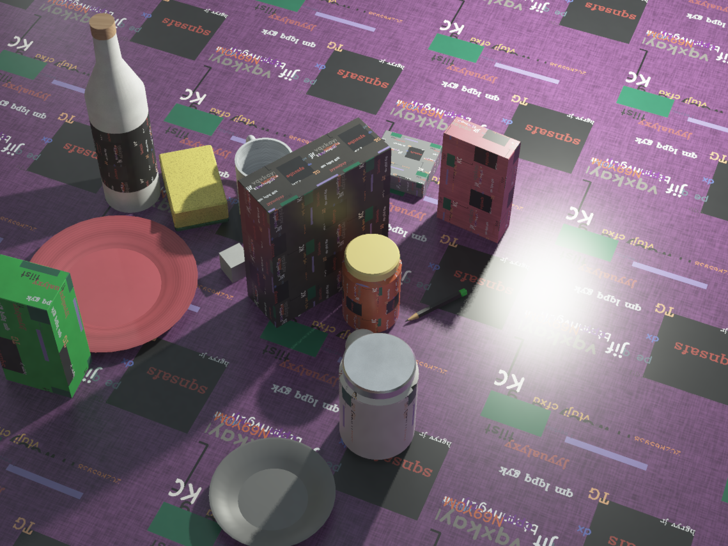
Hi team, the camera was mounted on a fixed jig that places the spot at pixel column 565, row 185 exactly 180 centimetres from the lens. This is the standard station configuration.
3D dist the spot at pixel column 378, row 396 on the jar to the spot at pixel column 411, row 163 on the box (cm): 46
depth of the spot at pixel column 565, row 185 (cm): 180
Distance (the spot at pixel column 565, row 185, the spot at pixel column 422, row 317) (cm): 30
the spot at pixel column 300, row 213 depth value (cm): 152
